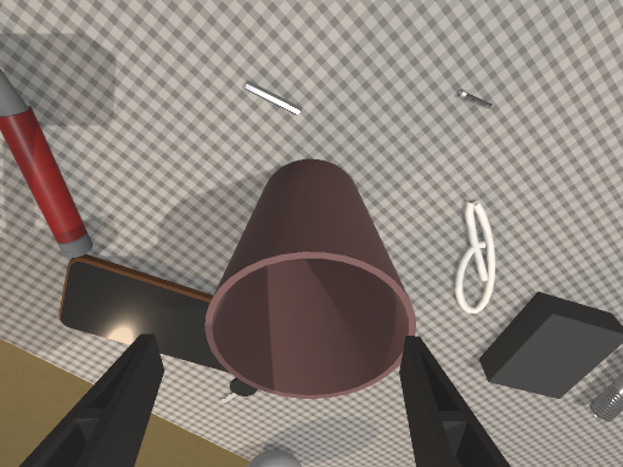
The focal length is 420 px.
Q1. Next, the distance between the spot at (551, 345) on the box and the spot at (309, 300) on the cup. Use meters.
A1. 0.199 m

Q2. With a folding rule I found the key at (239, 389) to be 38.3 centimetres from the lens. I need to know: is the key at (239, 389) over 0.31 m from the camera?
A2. yes

